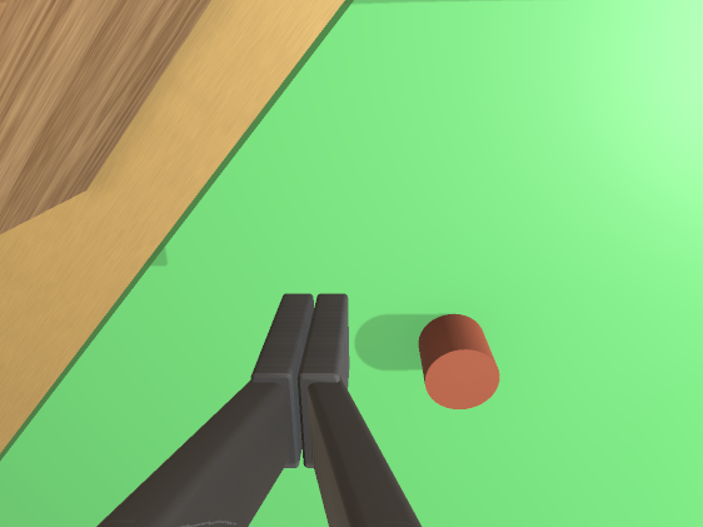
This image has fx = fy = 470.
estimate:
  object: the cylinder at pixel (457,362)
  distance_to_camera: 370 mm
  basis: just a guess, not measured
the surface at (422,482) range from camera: 201 mm
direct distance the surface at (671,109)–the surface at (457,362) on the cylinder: 99 mm
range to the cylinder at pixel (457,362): 148 mm
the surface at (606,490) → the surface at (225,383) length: 168 mm
